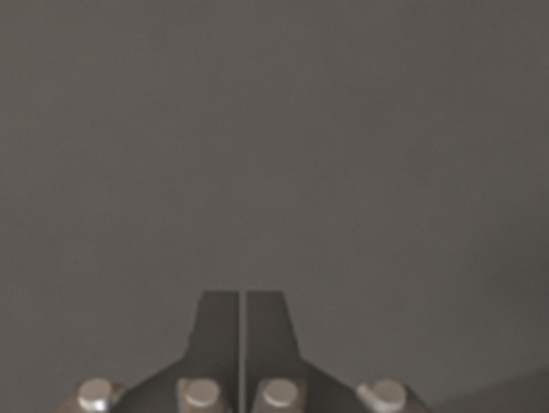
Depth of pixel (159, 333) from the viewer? 9 in
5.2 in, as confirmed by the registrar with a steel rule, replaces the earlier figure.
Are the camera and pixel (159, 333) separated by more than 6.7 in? no
